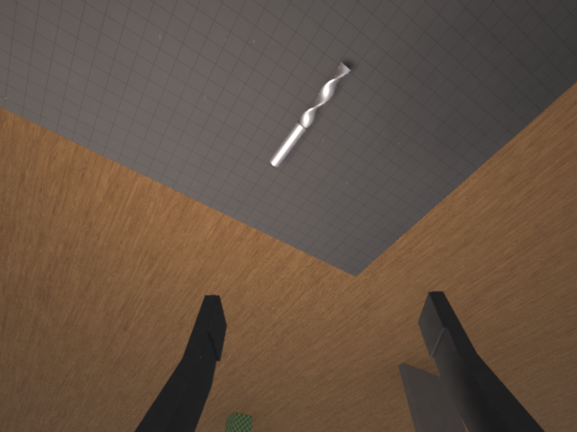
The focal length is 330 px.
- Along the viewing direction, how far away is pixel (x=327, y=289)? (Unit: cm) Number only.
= 176
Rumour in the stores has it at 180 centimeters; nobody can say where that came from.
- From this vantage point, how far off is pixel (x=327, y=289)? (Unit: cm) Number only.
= 176
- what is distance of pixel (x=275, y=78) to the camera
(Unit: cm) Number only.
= 30
